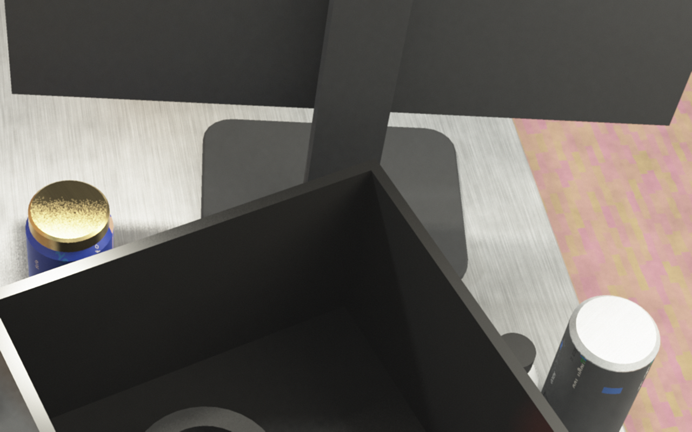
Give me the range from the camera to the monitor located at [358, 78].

113.1 centimetres, roughly.

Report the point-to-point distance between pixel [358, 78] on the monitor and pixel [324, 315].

20.1 centimetres or so.

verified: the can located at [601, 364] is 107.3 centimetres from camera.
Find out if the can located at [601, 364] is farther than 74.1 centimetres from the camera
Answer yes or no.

yes

